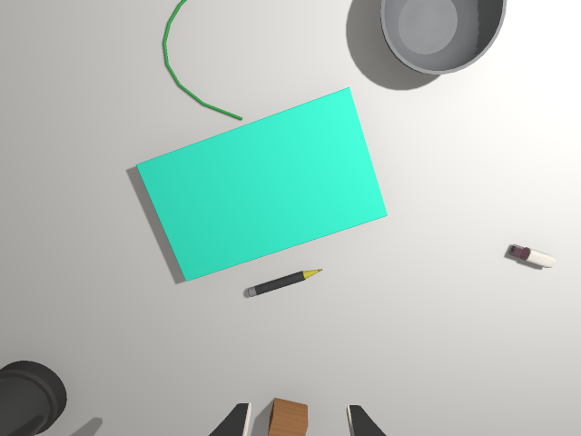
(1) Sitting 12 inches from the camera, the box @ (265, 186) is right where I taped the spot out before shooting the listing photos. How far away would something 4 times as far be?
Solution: 48 inches.
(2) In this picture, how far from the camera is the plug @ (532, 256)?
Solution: About 12.6 inches.
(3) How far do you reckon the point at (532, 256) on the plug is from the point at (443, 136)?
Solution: About 5.3 inches.
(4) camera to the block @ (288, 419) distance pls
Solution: About 13.5 inches.
